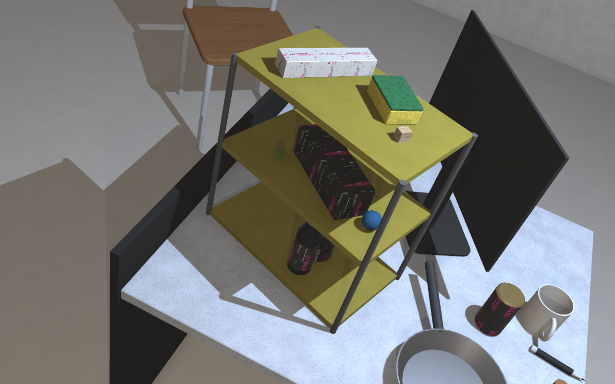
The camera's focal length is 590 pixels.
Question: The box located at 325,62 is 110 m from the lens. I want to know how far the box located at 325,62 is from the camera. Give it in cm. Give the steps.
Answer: 110 m can't be right, so I'll go by the picture.
Actual size ≈ 20.0 cm
Endpoints: (275, 63), (376, 62)
Apparent size = sqrt((376 - 275)^2 + (63 - 62)^2) = 101 px
Distance = focal length * actual size / apparent size = 590 * 20.0 / 101 = 116.8 cm
